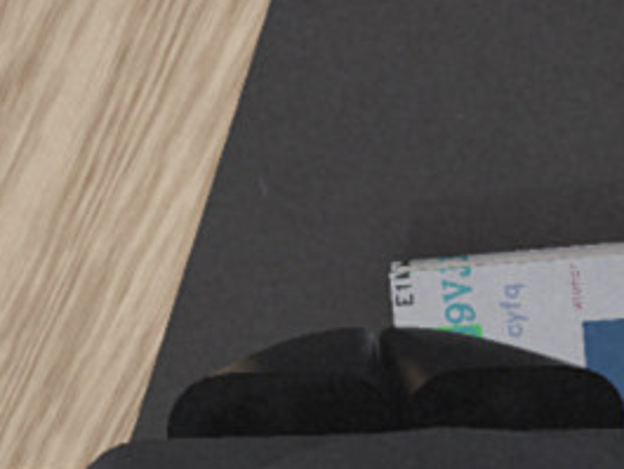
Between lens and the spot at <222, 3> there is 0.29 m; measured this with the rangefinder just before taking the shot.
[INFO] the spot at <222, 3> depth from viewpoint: 0.29 m
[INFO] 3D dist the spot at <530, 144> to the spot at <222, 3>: 0.109 m
